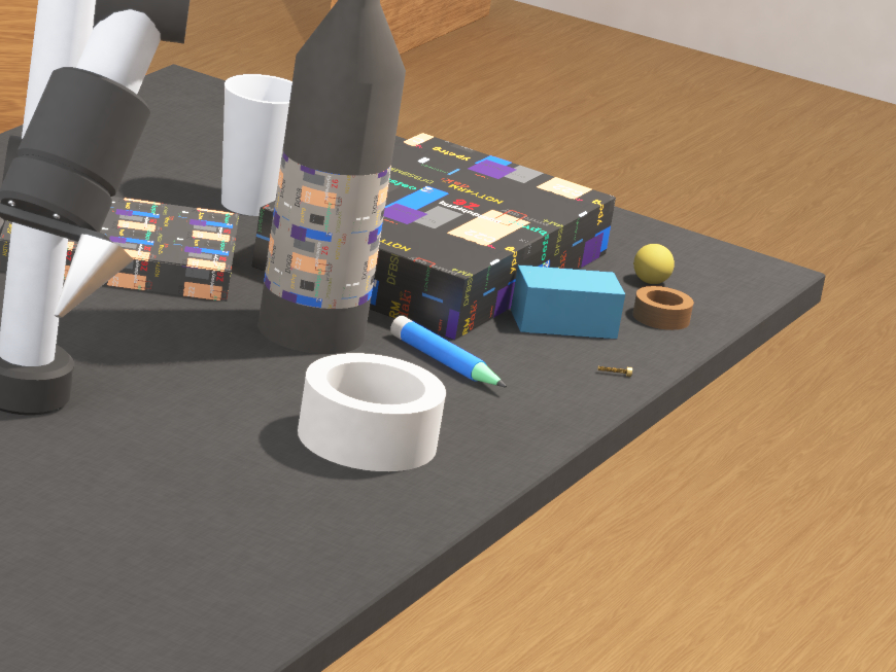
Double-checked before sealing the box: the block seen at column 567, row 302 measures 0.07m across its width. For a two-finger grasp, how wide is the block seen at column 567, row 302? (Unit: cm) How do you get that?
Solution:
True size = 7.0 cm (your figure)
So the width is 7.0 cm.
